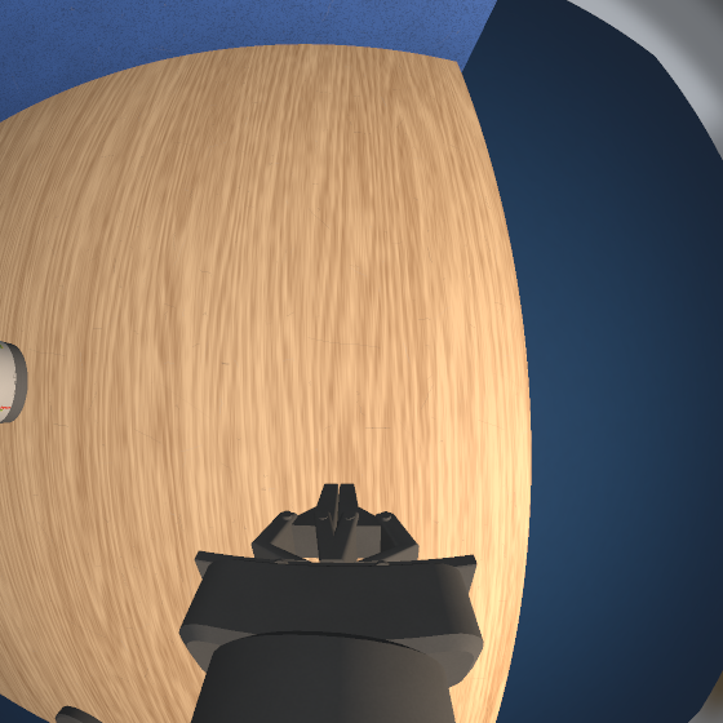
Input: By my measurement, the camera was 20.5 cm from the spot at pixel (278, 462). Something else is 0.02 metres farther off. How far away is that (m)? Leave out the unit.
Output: 0.225
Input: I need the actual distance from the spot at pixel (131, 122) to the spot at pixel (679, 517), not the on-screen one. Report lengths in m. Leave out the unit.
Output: 2.287
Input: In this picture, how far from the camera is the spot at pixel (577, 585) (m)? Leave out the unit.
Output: 0.965
